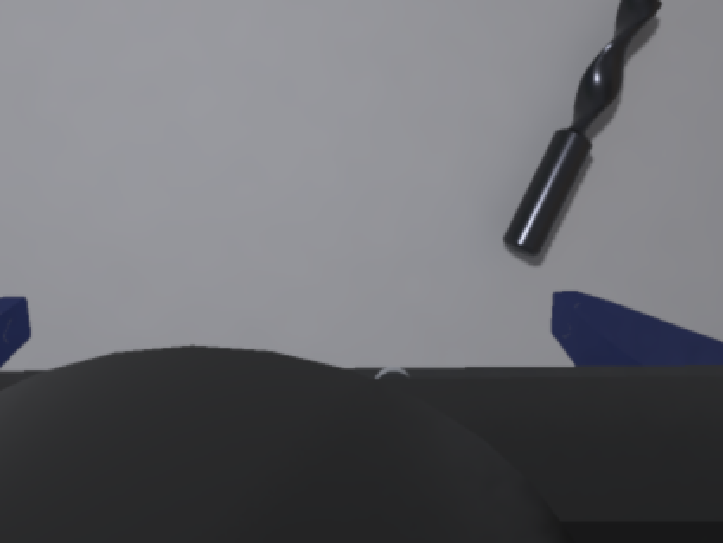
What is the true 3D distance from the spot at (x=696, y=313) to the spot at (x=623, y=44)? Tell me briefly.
Estimated: 9 cm.

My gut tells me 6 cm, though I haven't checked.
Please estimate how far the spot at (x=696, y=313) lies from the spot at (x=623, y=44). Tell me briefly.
9 cm or so.

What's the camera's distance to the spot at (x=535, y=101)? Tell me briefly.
Approximately 22 cm.

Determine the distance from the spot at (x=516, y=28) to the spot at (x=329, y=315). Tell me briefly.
About 11 cm apart.

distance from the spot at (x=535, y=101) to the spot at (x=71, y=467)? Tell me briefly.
I get 21 cm.

